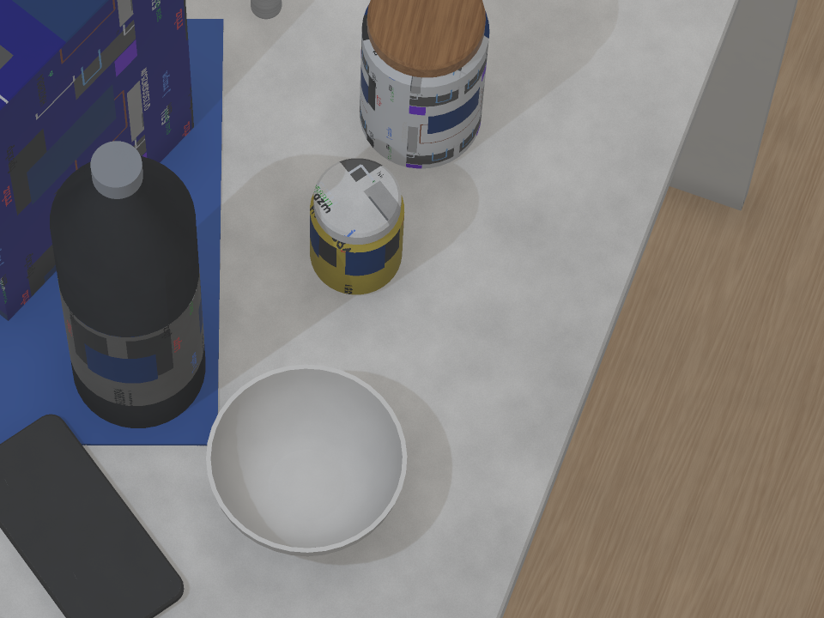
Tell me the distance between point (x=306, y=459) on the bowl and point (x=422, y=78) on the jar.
0.26 meters
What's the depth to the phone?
2.37 meters
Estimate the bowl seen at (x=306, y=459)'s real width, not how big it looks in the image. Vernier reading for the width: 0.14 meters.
0.14 meters
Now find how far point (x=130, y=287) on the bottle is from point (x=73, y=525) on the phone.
0.26 meters
